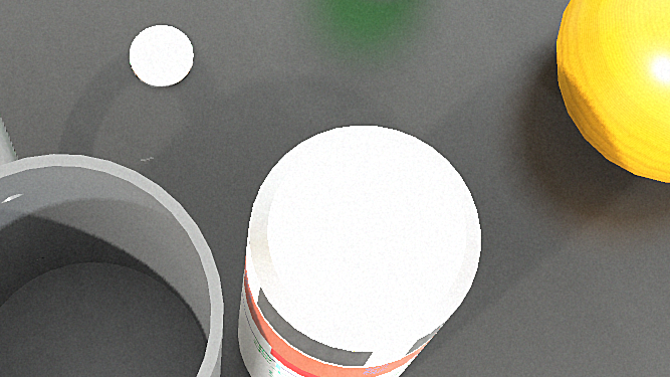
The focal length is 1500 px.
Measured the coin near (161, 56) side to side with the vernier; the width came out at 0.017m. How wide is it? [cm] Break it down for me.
Actual size = 1.7 cm, as given
No estimate is needed, so the answer is 1.7 cm.
